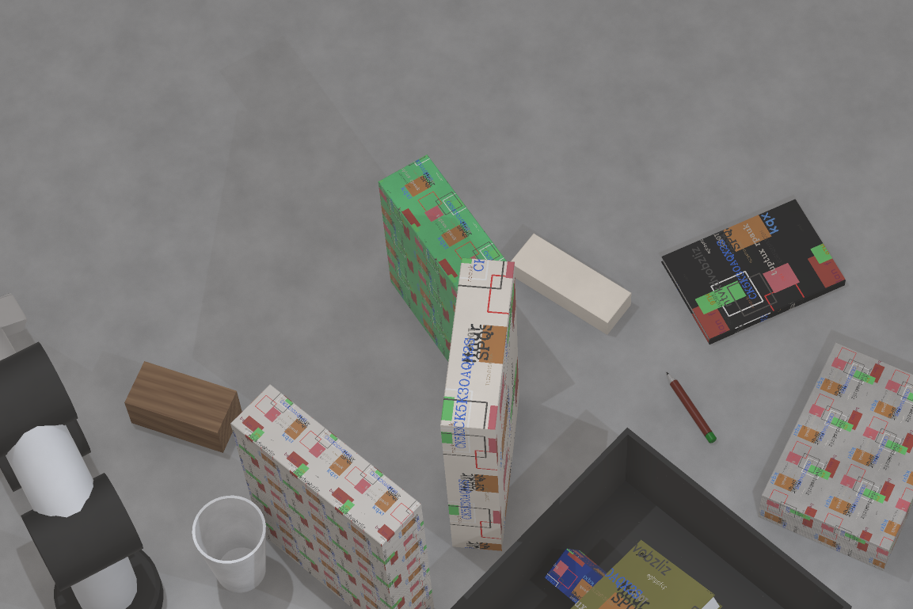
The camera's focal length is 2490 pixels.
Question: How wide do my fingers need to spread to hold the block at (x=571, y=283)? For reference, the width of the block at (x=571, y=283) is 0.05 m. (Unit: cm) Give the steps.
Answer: Physical size ≈ 5.0 cm, as given
Answer: 5.0 cm
